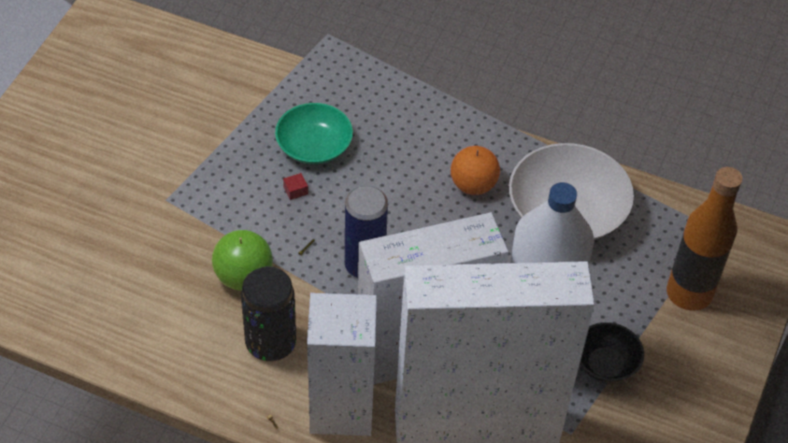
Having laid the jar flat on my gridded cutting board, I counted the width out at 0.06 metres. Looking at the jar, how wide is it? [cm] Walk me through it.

Physical size ≈ 6.0 cm (your figure)
No estimate is needed, so the answer is 6.0 cm.
